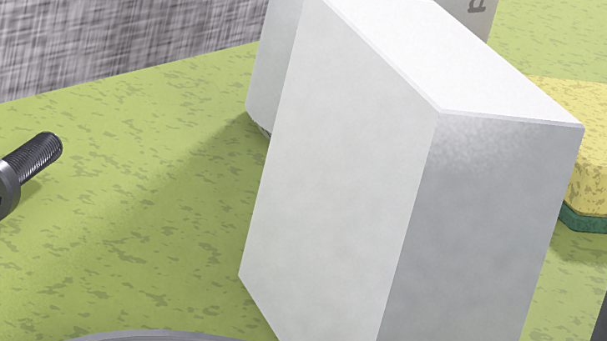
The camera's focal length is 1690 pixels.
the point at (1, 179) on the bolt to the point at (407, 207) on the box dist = 14 cm
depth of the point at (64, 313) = 44 cm
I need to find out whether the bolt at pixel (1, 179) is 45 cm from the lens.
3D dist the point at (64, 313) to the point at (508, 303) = 12 cm
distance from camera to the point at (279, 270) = 46 cm
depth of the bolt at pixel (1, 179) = 47 cm
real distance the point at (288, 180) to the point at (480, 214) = 8 cm
